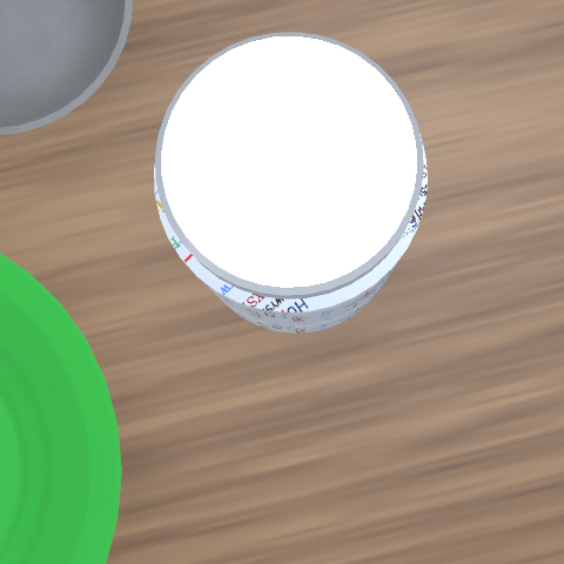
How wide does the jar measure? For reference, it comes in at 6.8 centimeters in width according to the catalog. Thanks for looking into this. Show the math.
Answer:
Physical span ≈ 6.8 cm (as stated)
Answer: 6.8 cm
